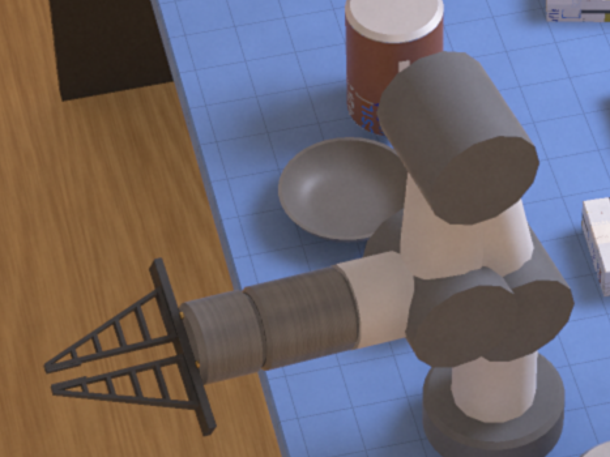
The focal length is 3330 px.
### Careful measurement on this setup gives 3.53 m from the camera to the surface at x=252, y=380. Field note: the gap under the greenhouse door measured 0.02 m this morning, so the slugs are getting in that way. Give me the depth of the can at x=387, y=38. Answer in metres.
2.47

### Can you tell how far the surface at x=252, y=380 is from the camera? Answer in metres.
3.53

